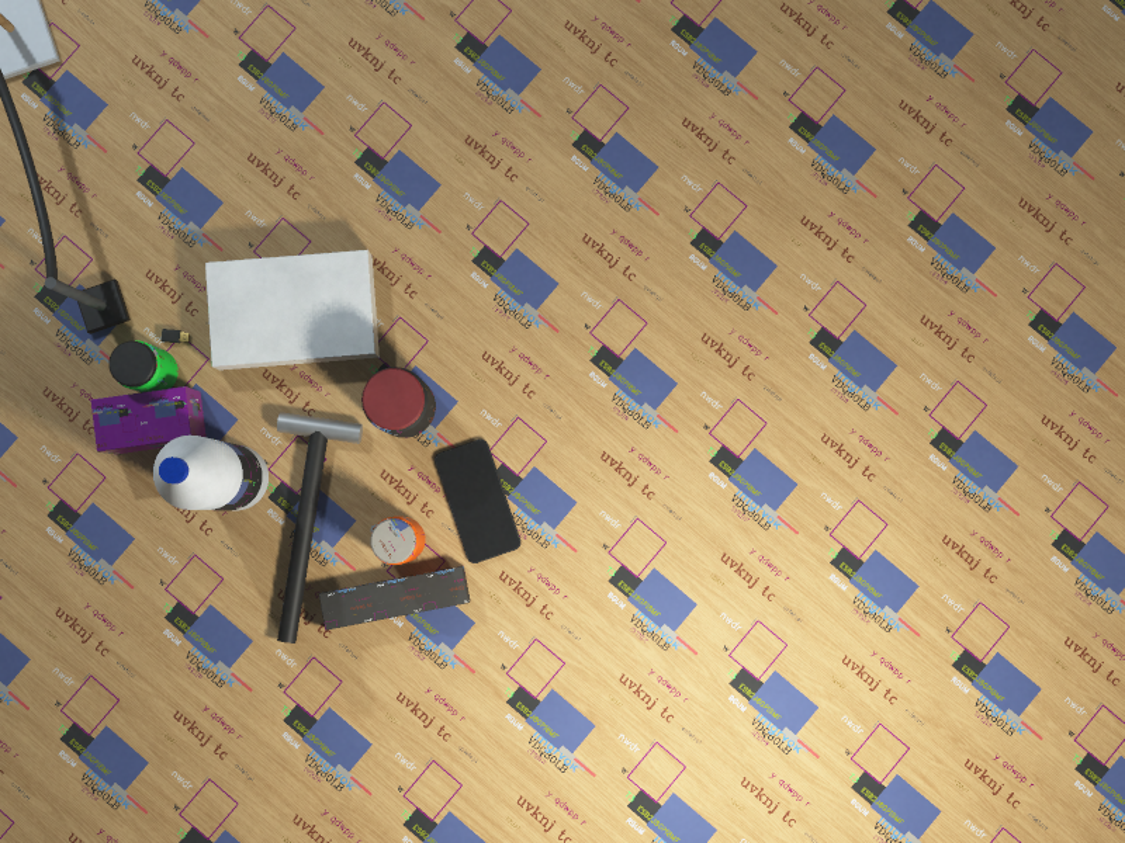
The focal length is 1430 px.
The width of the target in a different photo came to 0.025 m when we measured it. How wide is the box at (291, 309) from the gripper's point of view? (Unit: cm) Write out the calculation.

Distance from the camera: about 188.0 cm
Endpoints: (287, 256), (296, 362)
Apparent size = sqrt((296 - 287)^2 + (362 - 256)^2) = 106 px
True size = distance from the camera * apparent size / focal length = 188.0 * 106 / 1430 = 13.9 cm
